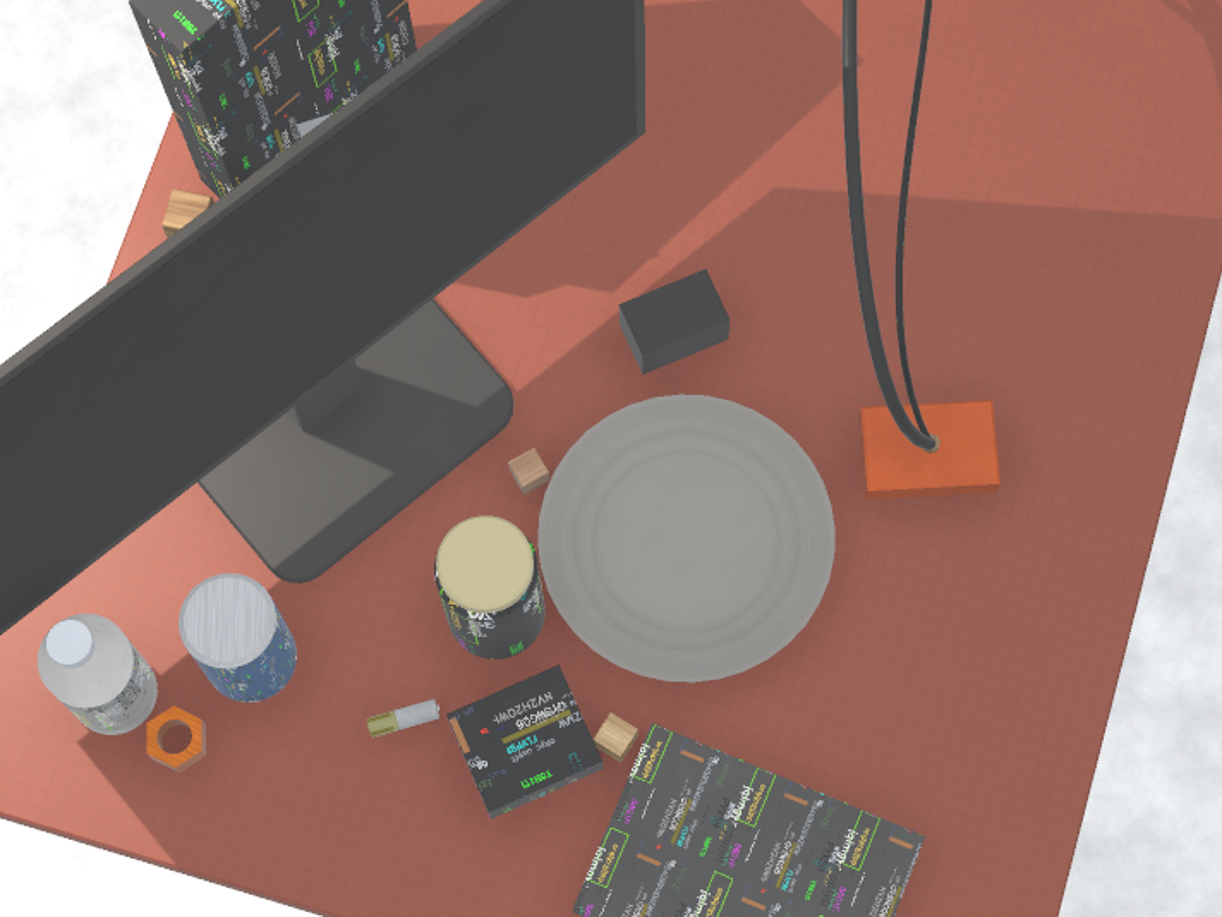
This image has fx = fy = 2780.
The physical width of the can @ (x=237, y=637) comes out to 0.06 m.
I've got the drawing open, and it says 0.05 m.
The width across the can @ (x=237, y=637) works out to 0.05 m.
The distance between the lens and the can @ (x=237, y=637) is 1.49 m.
